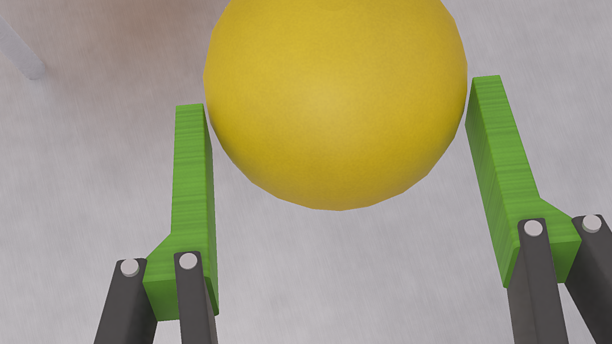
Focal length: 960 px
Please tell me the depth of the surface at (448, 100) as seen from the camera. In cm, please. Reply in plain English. Somewhere near 26.5cm.
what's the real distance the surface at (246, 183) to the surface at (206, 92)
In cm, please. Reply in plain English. It comes to 90.4cm.
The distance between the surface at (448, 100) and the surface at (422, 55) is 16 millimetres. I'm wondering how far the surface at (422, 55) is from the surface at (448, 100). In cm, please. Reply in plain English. Straight line: 1.6cm.
